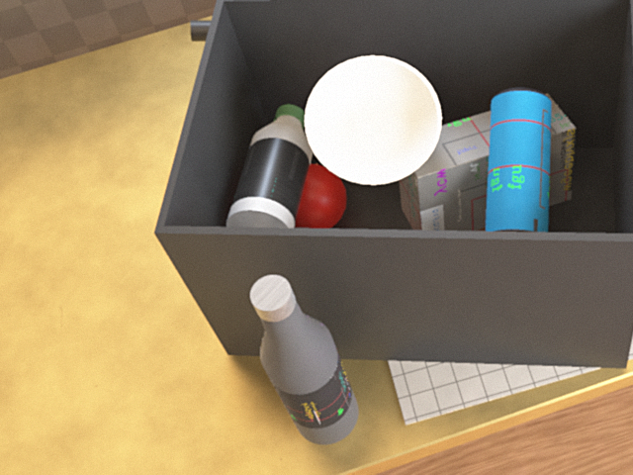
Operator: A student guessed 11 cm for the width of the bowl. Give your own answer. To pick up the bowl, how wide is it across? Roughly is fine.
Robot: The span of the bowl from edge to edge is 12 cm.
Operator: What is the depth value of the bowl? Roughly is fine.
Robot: In camera coordinates, the bowl has a depth of 86 cm.
